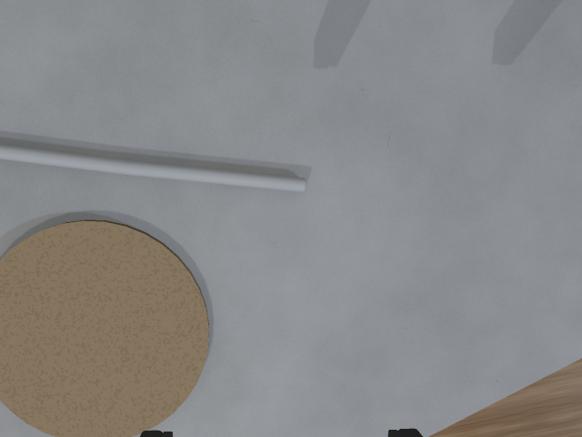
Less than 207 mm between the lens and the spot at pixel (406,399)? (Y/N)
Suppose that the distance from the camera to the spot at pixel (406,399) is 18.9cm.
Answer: Y
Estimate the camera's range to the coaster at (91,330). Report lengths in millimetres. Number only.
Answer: 165
